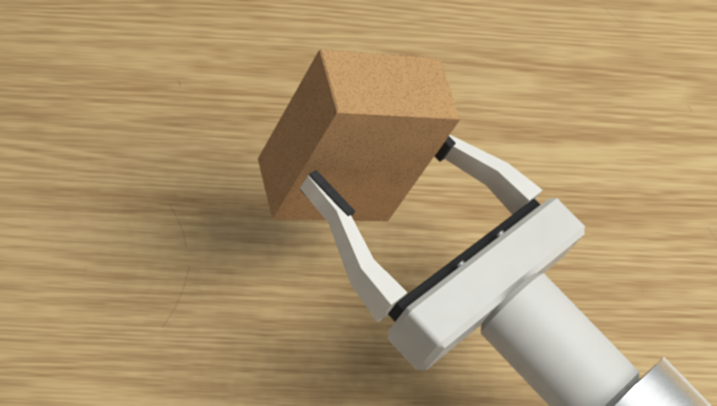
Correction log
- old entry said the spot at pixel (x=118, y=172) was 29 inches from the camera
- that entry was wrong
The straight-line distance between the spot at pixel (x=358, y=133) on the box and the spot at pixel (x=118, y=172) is 8.3 inches.
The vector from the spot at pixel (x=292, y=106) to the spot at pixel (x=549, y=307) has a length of 6.4 inches.
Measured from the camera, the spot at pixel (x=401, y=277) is 33.9 inches away.
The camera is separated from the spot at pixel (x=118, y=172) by 34.8 inches.
